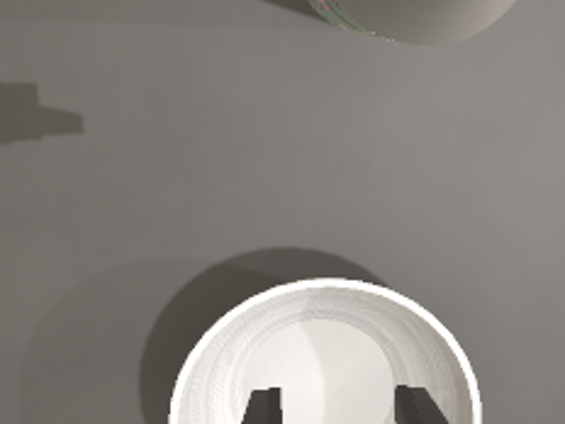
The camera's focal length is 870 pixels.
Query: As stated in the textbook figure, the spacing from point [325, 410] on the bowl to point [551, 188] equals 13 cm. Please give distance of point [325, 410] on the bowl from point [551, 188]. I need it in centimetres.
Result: 13 centimetres
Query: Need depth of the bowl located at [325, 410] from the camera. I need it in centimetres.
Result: 36.4 centimetres
